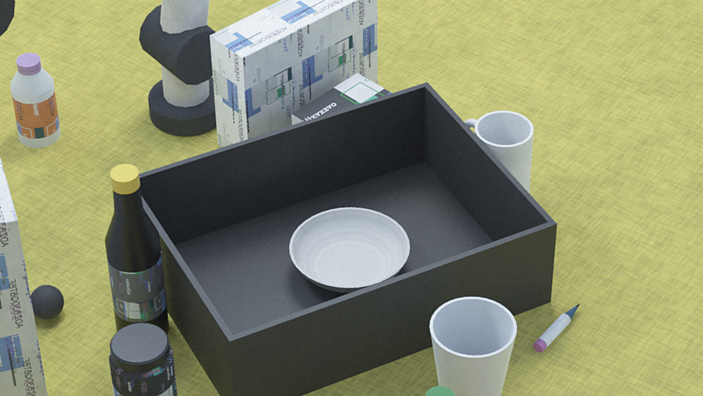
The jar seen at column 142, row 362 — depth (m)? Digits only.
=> 1.87
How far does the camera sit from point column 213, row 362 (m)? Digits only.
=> 1.98
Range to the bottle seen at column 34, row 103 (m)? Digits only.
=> 2.29
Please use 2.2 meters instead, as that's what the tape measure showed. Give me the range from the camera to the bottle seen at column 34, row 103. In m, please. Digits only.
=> 2.2
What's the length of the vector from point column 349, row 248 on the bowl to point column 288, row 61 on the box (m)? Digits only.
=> 0.24
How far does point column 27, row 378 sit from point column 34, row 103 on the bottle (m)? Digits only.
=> 0.47
